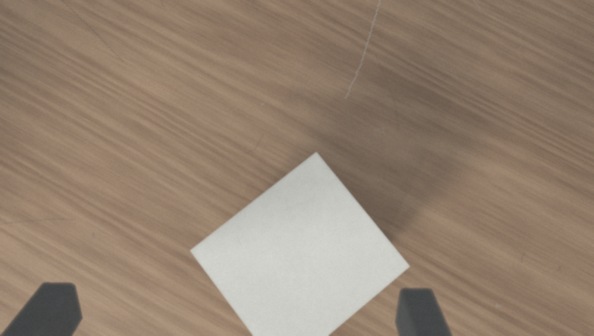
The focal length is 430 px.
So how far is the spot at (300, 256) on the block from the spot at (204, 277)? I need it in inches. 2.3
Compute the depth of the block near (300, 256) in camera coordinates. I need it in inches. 4.5
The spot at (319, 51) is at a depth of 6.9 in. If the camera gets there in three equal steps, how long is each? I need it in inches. 2.3
